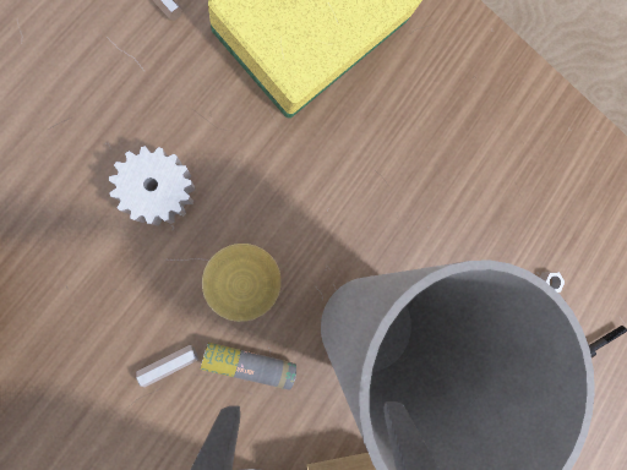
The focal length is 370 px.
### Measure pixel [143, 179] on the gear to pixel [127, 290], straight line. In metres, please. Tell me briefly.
About 0.061 meters apart.

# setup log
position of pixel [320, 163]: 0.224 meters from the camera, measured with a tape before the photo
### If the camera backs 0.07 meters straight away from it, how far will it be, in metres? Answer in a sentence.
That comes to 0.294 meters.

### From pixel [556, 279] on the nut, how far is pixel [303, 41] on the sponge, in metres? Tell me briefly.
0.22 meters

